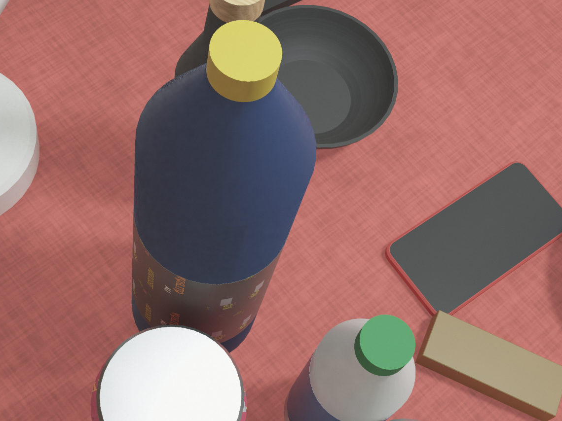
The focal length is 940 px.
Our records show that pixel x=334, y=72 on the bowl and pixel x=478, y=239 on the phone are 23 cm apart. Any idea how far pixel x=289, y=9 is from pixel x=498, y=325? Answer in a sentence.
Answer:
A string stretched from pixel x=289, y=9 to pixel x=498, y=325 would measure 37.7 cm.
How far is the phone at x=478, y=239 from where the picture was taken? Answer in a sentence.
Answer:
The phone at x=478, y=239 has a depth from the camera of 92.4 cm.
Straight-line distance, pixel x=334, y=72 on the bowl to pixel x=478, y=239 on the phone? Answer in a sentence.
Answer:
Between pixel x=334, y=72 on the bowl and pixel x=478, y=239 on the phone, the distance is 23 cm.
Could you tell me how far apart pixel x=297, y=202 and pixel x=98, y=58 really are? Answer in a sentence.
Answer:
Pixel x=297, y=202 and pixel x=98, y=58 are 43.9 cm apart.
